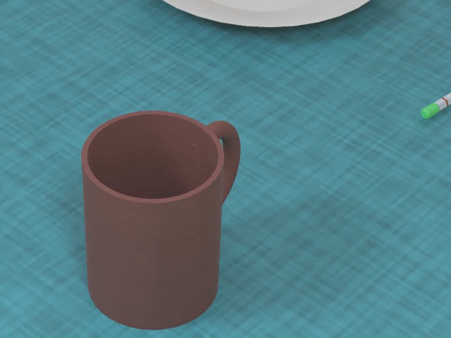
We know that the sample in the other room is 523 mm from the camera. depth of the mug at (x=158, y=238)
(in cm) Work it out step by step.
Physical size ≈ 7.2 cm
Opposite edges: (83, 208), (220, 231)
Size in pixels = sqrt((220 - 83)^2 + (231 - 208)^2) = 139 px
Focal length ≈ 1360 px
Distance = focal length * physical size / size in pixels = 1360 * 7.2 / 139 = 70.4 cm
